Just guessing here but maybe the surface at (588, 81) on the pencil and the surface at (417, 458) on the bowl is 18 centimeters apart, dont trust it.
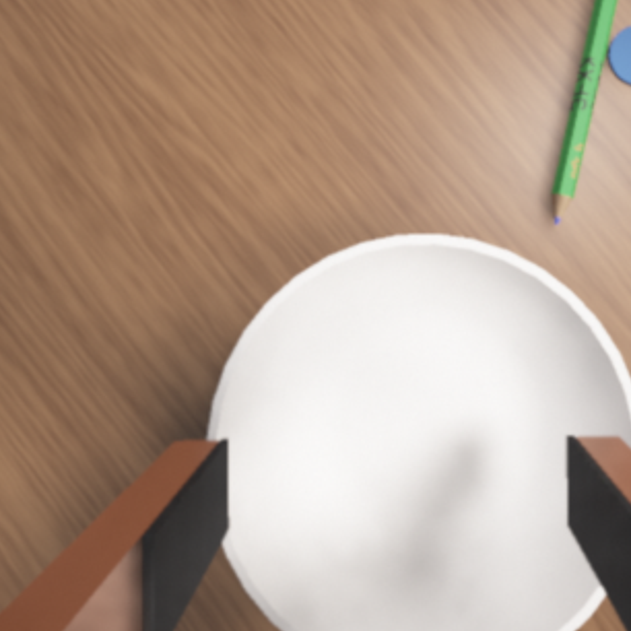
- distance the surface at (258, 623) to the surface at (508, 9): 25.9 centimeters
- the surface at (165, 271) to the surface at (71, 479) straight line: 8.8 centimeters
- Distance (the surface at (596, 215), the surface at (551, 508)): 10.9 centimeters
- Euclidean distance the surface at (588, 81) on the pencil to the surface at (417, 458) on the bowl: 15.9 centimeters
